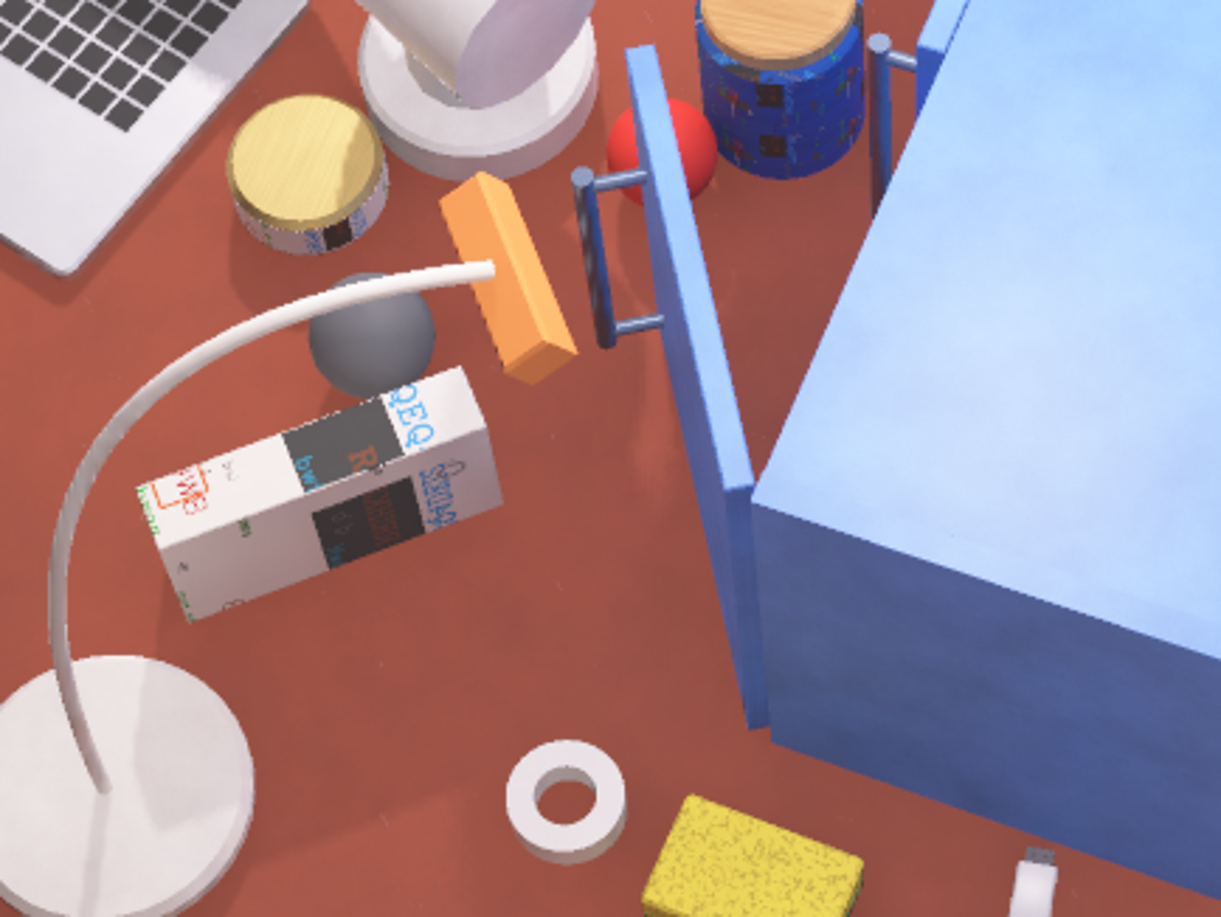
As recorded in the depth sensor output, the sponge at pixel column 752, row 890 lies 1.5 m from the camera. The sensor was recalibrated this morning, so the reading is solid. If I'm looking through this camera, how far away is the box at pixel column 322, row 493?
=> 1.53 m
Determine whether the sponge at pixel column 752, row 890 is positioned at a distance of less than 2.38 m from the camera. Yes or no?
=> yes
